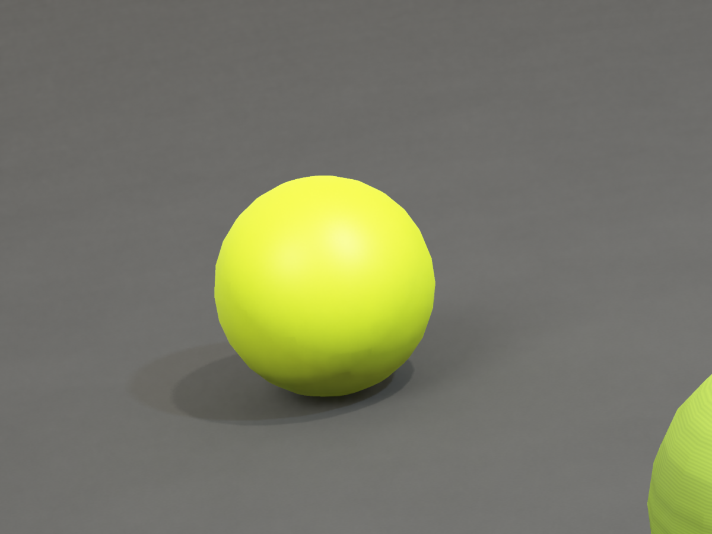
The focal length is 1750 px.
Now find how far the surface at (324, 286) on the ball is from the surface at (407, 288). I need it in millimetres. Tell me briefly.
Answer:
My estimate is 26 millimeters.
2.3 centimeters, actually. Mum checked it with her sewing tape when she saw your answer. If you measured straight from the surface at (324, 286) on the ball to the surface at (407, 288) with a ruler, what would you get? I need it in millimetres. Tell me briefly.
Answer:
According to the information above, 23 millimeters.
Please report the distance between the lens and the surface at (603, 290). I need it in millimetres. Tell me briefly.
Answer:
It's 522 millimeters away.
